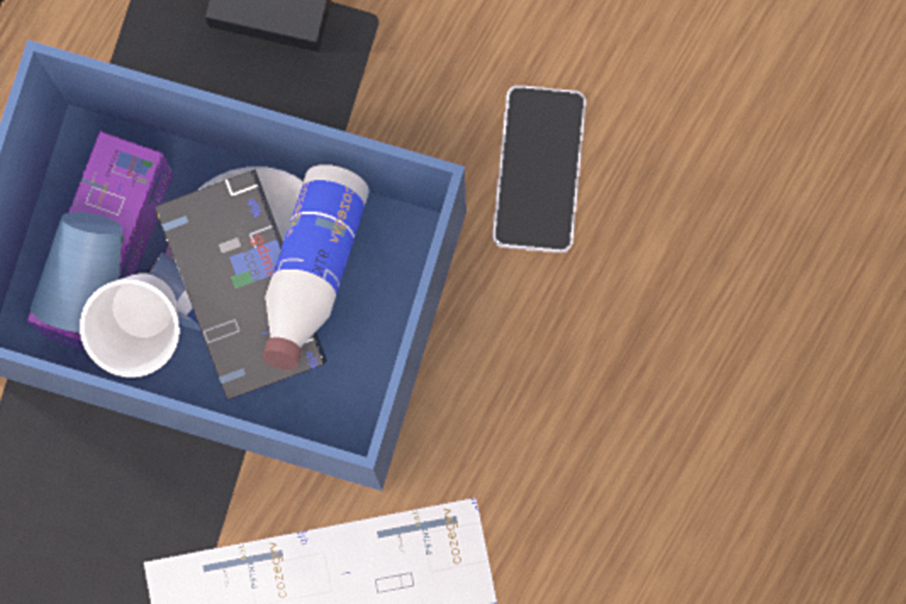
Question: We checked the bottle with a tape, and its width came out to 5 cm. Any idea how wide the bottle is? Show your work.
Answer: Real span ~ 5.0 cm, as given
So the width is 5.0 cm.
